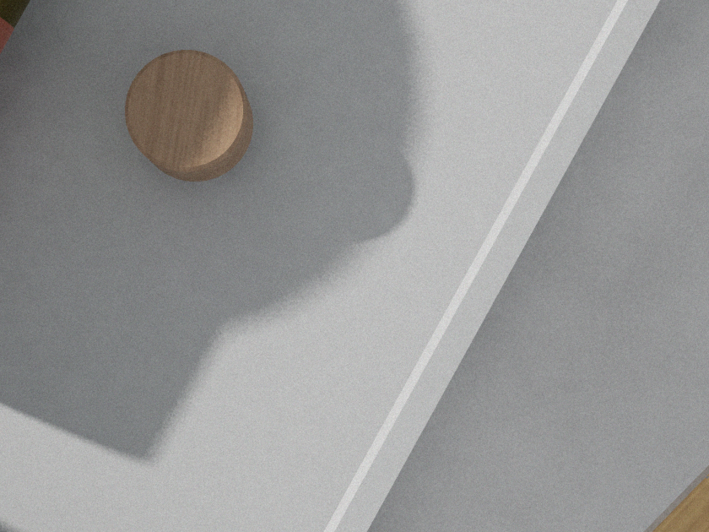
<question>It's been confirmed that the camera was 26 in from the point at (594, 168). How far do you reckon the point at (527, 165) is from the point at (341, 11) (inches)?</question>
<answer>About 3.2 in</answer>
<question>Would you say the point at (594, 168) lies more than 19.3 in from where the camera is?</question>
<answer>Yes</answer>
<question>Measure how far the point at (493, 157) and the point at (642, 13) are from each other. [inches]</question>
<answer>About 4.1 in</answer>
